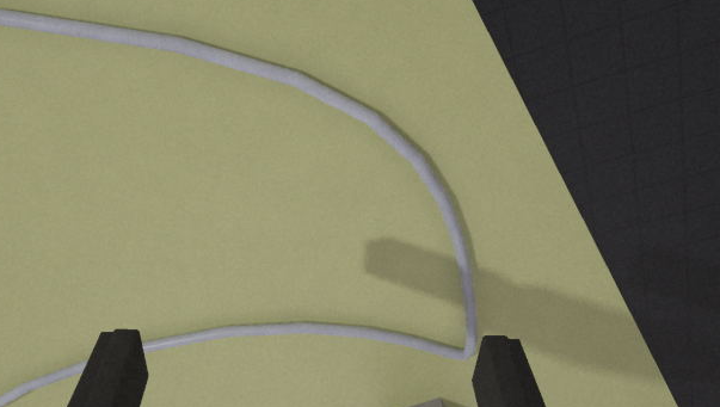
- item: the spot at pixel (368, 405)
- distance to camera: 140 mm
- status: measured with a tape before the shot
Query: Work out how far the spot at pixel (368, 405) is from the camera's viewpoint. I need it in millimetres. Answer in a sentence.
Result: The camera is separated from the spot at pixel (368, 405) by 140 mm.
